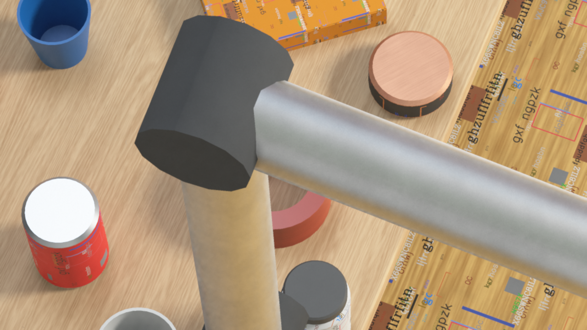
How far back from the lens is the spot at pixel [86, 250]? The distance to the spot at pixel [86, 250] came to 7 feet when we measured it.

The camera is separated from the spot at pixel [86, 250] by 7 feet.

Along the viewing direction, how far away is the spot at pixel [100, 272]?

The scene depth at the spot at pixel [100, 272] is 7.2 feet.

